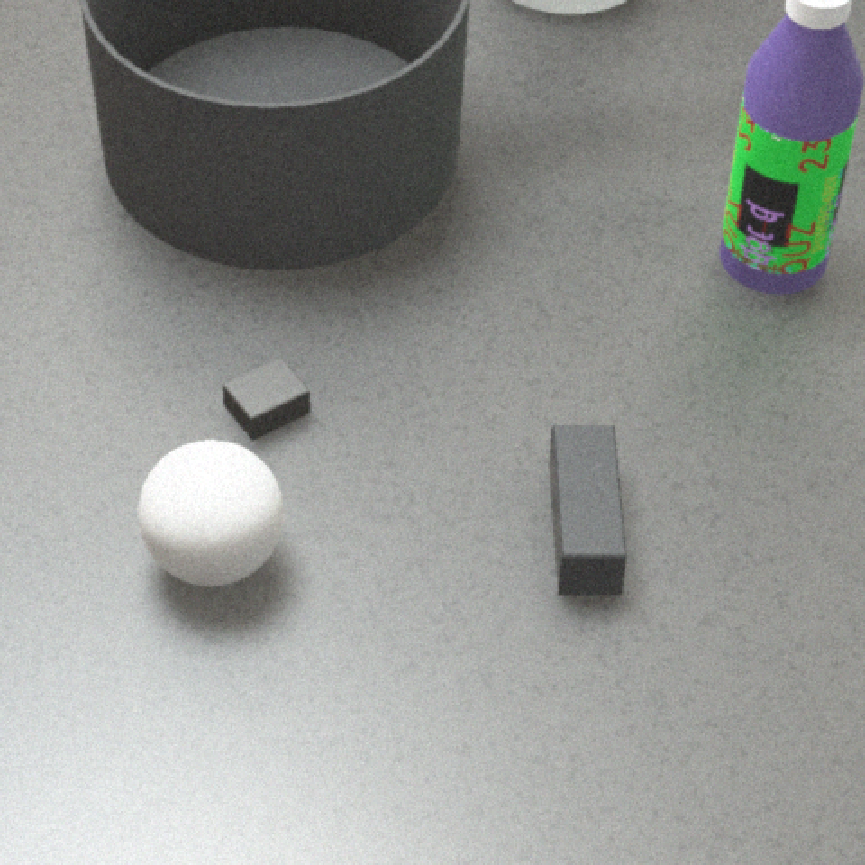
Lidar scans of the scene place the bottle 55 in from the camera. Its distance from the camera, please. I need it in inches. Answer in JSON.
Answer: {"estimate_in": 55}
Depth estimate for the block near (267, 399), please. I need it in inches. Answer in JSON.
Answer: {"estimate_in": 55.3}
